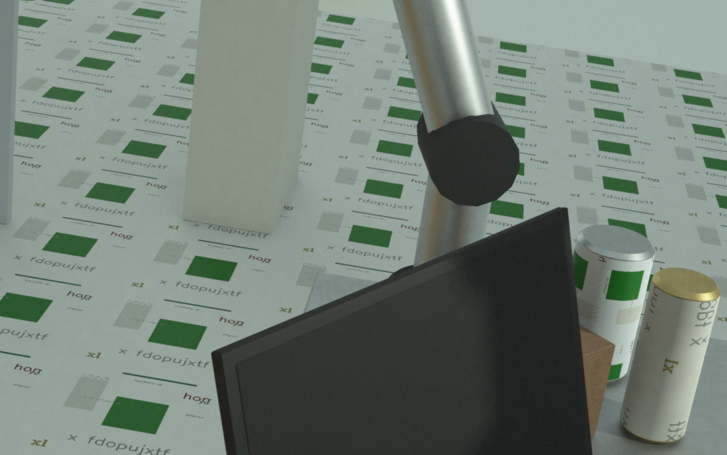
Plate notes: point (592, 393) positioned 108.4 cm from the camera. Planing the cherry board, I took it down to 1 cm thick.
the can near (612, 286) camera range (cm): 114.9
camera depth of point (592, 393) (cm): 108.4
